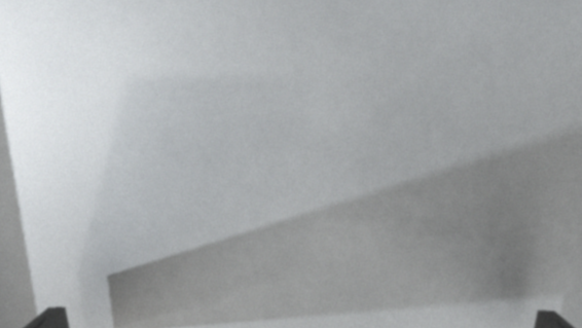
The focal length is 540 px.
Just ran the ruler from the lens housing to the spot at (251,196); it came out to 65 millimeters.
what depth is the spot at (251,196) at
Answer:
65 millimeters
